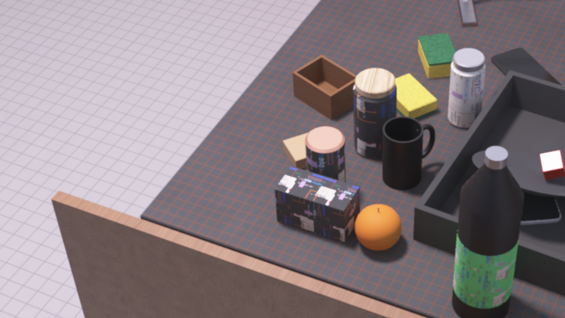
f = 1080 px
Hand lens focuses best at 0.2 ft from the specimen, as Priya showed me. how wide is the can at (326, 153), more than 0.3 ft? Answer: no
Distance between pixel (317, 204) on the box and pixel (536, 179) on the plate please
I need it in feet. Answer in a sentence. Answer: Measured point to point, pixel (317, 204) on the box and pixel (536, 179) on the plate are 1.2 ft apart.
